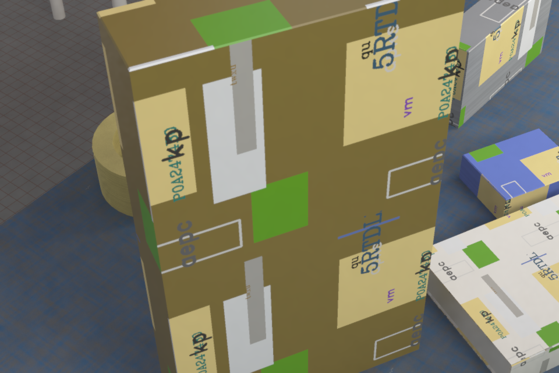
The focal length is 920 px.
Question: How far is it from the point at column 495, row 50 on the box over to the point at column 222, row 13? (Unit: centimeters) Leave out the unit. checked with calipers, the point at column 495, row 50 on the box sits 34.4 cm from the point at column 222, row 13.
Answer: 34.4

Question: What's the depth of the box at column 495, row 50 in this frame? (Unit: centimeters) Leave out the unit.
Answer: 63.8

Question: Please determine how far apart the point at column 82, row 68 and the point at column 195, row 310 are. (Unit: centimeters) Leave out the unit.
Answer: 110.7

